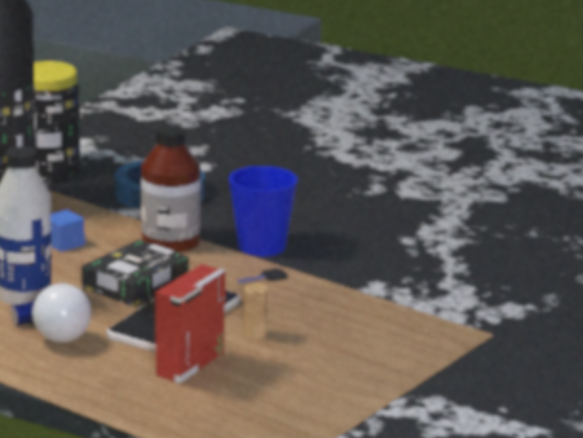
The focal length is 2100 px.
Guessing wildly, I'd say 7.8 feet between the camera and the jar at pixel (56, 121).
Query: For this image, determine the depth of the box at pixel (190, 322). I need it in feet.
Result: About 6.5 feet.
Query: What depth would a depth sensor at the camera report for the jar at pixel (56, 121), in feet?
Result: Roughly 7.9 feet from the viewpoint.
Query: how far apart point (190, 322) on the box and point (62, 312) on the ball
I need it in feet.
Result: Somewhere around 0.4 feet.
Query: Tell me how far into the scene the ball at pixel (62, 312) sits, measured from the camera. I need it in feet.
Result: Estimated at 6.6 feet.
